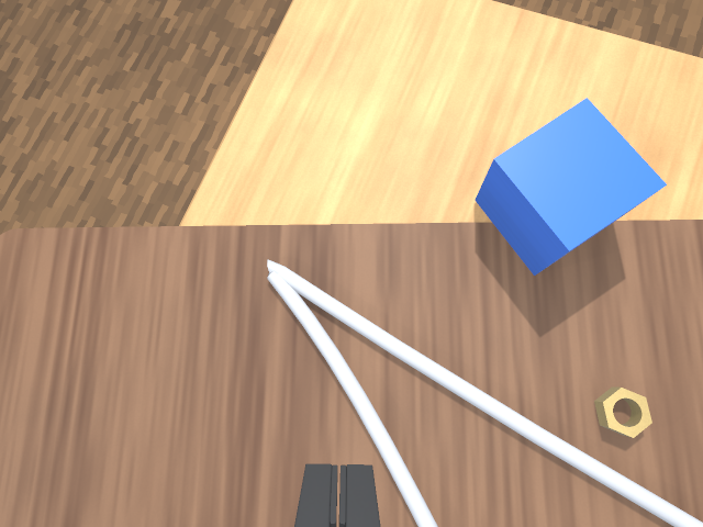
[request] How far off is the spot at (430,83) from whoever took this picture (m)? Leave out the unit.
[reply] 0.231
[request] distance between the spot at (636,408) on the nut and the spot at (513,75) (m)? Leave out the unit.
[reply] 0.156
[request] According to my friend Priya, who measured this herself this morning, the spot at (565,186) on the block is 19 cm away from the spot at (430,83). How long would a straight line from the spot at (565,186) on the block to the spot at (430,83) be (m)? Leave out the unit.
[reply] 0.19
